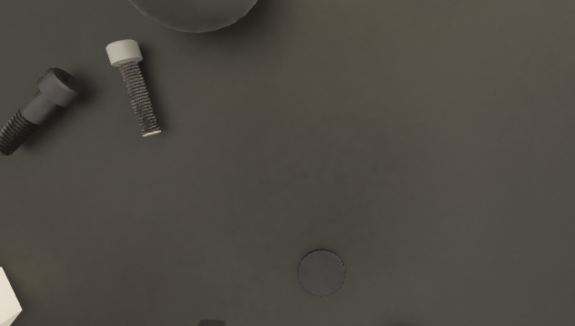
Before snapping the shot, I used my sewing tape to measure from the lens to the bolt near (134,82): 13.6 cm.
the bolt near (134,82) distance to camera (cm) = 13.6
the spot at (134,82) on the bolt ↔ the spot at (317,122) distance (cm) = 5.9
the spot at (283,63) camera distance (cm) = 13.8
